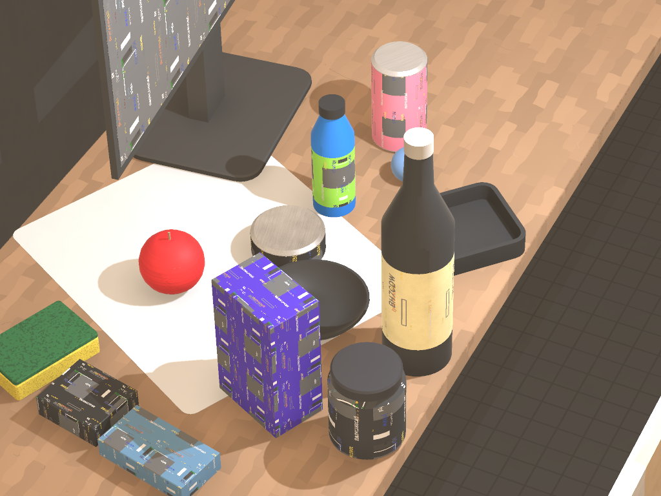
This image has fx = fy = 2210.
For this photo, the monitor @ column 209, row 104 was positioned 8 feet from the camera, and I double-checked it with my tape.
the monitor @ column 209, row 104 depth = 8 feet
